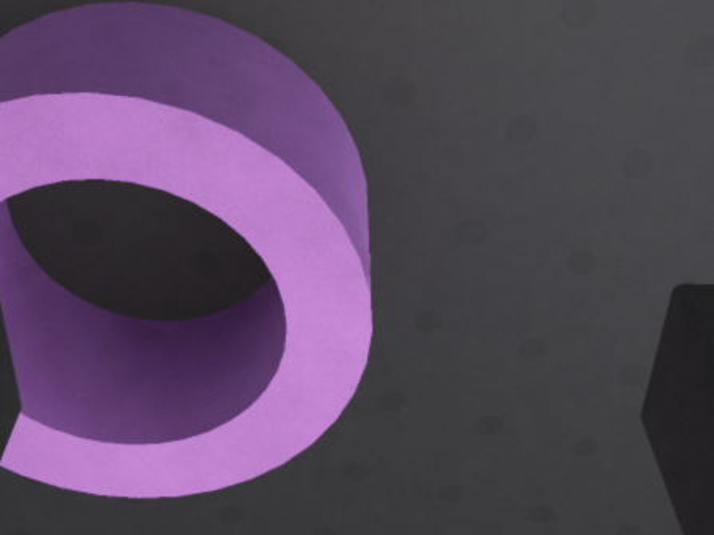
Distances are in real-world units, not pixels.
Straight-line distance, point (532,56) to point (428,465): 143 mm.
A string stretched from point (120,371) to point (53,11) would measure 95 mm.
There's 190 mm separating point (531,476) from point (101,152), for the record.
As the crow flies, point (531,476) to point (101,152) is 190 mm.
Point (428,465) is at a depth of 317 mm.
